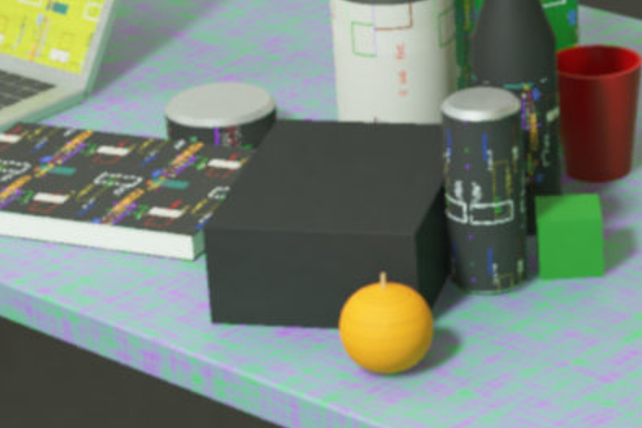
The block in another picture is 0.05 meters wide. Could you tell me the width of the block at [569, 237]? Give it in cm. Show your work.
Depth ≈ 205.9 cm
Edges: (538, 238), (602, 235)
Span in pixels = √((602 - 538)² + (238 - 235)²) = 64 px
Focal length ≈ 3030 px
Real span = depth × span in pixels / focal length = 205.9 × 64 / 3030 = 4.3 cm
